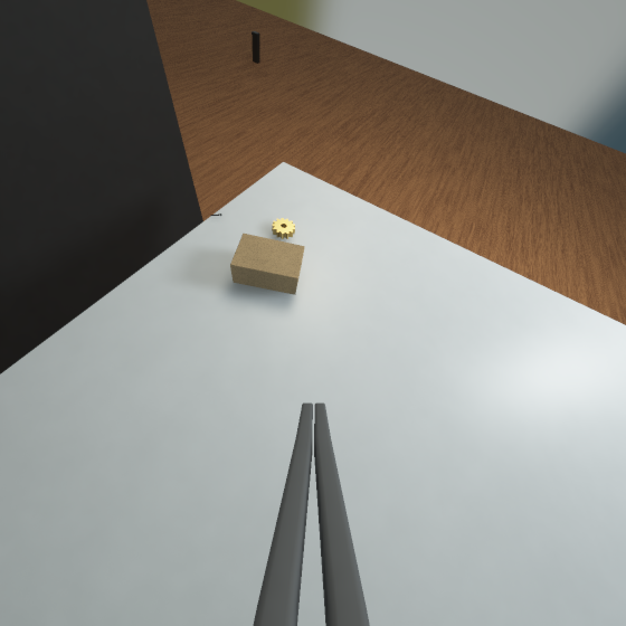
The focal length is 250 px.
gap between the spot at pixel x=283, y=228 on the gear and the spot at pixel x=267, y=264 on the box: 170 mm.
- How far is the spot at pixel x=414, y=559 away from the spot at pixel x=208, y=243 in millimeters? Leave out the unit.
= 706
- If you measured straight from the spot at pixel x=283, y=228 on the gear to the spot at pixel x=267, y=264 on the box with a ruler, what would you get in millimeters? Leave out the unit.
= 170
